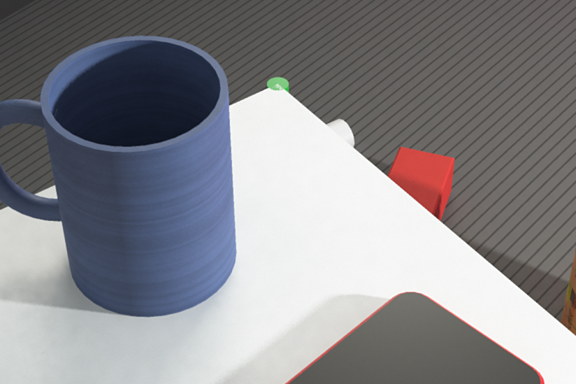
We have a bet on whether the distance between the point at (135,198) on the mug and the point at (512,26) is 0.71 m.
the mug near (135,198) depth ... 0.491 m.
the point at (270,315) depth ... 0.537 m.
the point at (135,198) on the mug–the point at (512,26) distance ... 0.659 m.
